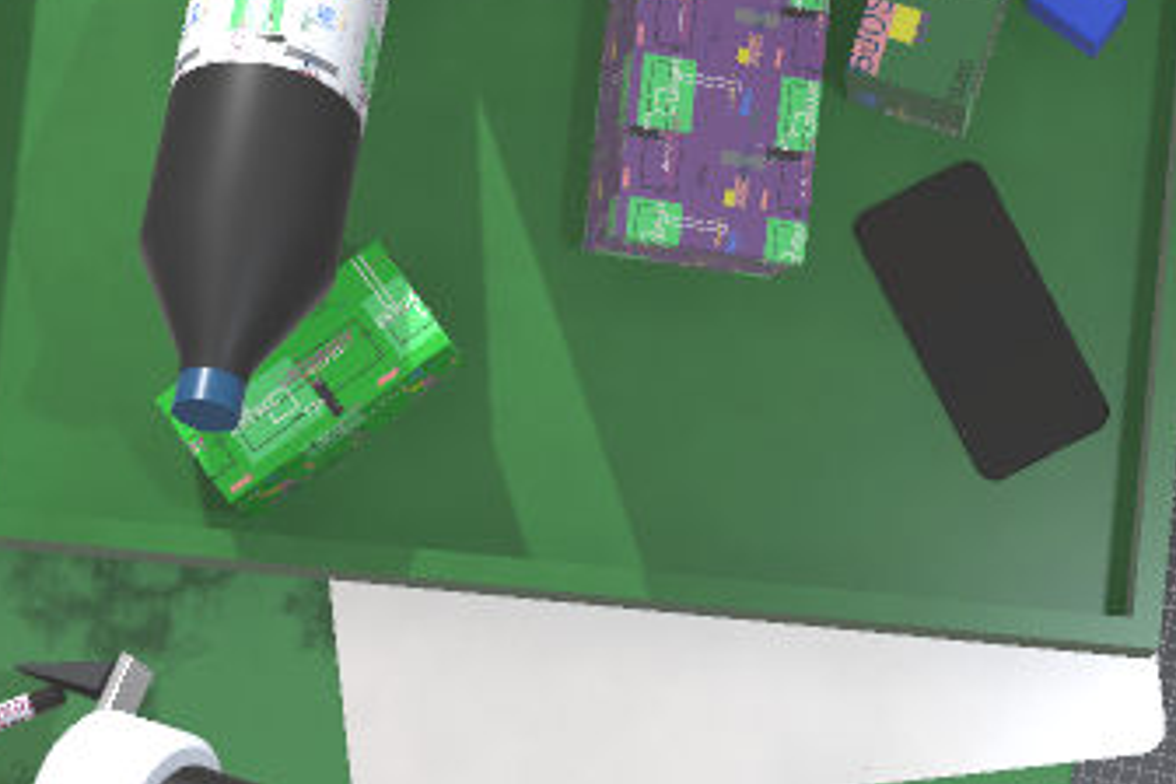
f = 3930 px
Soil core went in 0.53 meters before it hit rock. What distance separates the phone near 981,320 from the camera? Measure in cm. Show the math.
True span: about 14.4 cm
Opposite edges: (911, 186), (1051, 453)
Apparent span = sqrt((1051 - 911)^2 + (453 - 186)^2) = 301 px
Distance = focal length * true span / apparent span = 3930 * 14.4 / 301 = 188.0 cm
